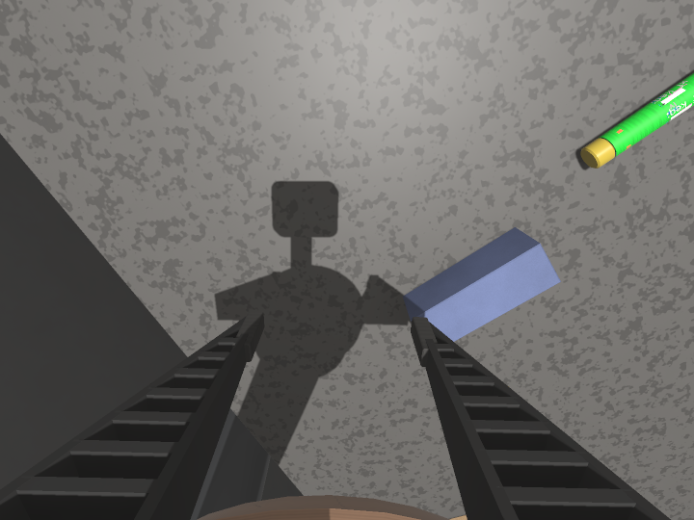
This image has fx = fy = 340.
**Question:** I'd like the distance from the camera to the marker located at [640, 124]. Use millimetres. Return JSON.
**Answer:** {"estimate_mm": 213}

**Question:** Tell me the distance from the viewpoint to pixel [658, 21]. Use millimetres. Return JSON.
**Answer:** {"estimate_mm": 205}

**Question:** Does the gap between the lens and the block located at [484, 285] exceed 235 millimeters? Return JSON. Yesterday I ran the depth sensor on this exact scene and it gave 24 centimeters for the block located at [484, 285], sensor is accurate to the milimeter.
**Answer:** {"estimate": true}

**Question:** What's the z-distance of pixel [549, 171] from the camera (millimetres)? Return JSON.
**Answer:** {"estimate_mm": 248}

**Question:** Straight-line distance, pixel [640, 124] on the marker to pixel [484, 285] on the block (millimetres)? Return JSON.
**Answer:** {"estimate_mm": 141}

